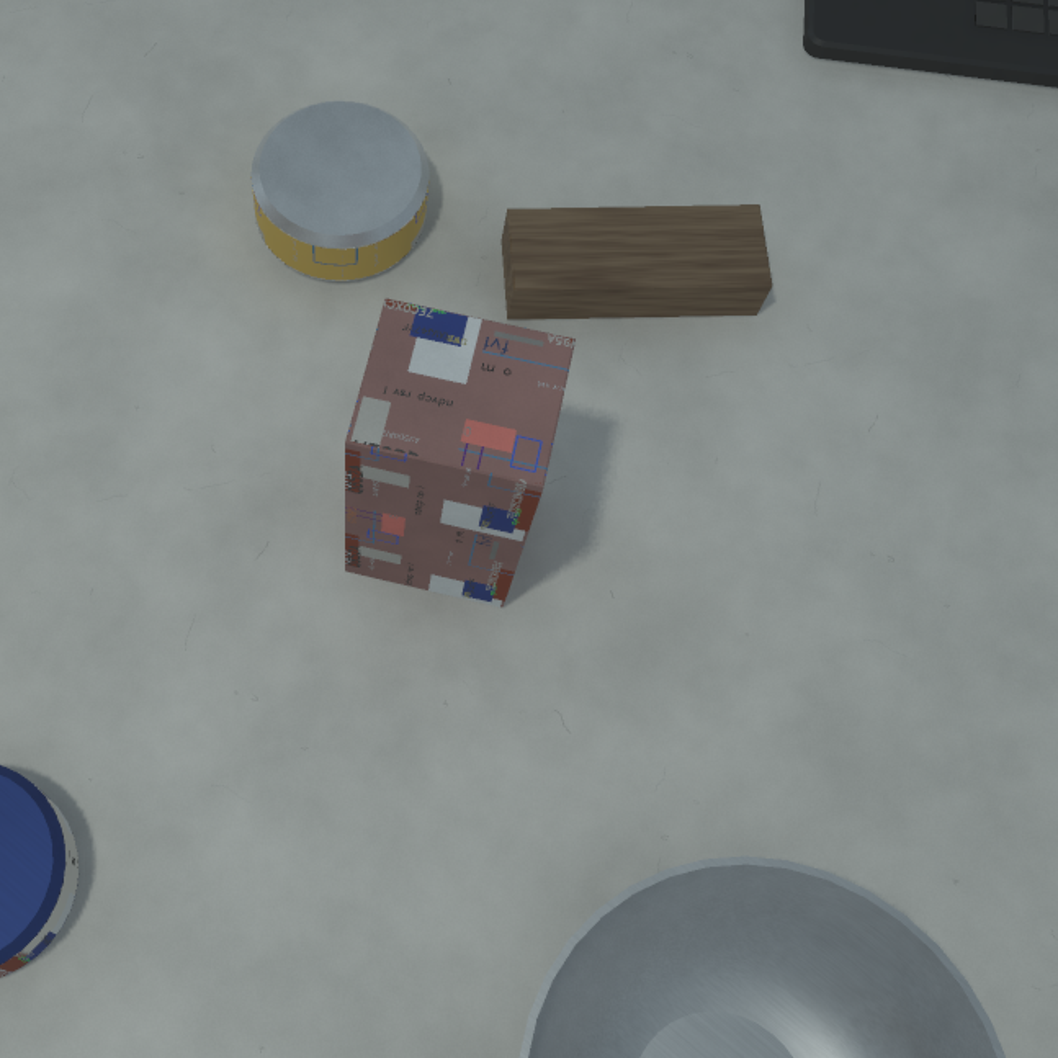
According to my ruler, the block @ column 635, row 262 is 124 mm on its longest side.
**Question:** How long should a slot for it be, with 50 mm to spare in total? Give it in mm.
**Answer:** 174

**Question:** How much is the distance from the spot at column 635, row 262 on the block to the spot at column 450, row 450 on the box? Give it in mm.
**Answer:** 205

